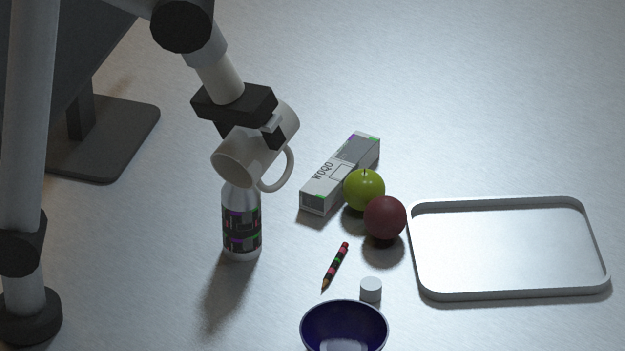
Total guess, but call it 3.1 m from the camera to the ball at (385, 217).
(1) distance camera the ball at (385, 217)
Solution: Approx. 2.28 m.
